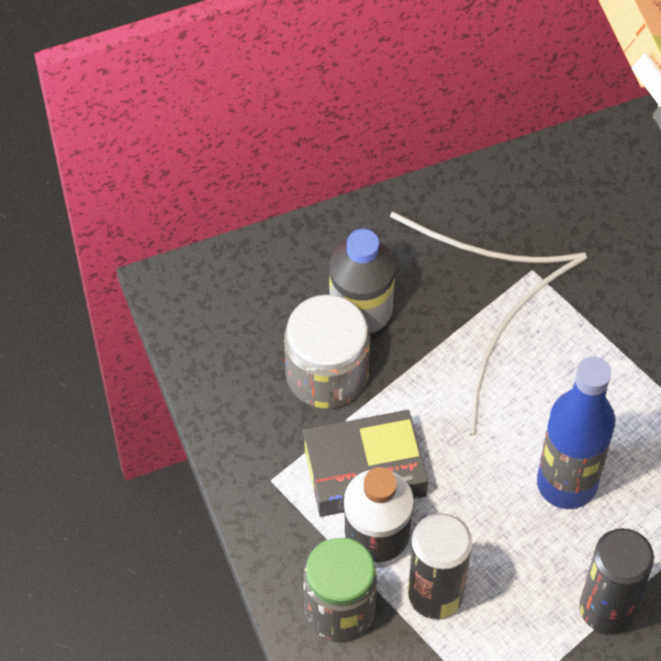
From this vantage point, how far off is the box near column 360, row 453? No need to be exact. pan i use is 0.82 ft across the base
Roughly 6 ft
